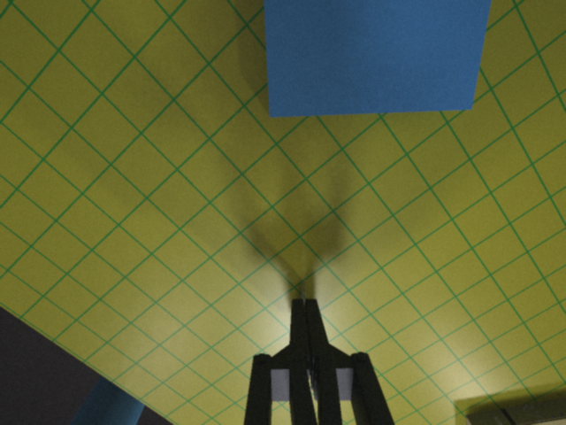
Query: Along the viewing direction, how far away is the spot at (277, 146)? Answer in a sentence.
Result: The camera sees the spot at (277, 146) at a depth of 13.7 cm.
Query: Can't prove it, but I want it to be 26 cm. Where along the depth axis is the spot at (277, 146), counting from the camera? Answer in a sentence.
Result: The depth at the spot at (277, 146) is 13.7 cm.
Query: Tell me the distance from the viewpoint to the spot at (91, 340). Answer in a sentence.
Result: The z-distance from the camera to the spot at (91, 340) is 17.5 cm.
